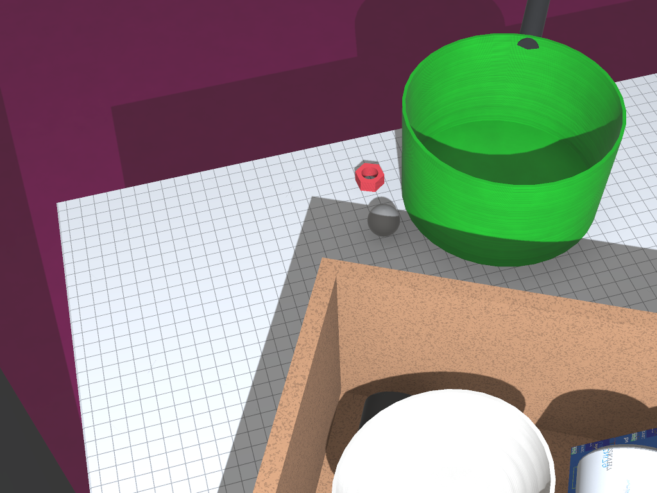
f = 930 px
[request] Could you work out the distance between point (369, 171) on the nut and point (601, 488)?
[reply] 17.7 inches
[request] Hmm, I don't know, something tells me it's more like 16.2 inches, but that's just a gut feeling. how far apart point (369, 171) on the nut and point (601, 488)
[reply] 17.7 inches
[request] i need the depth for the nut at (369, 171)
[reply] 37.1 inches
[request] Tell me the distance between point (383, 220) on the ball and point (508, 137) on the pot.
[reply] 7.4 inches
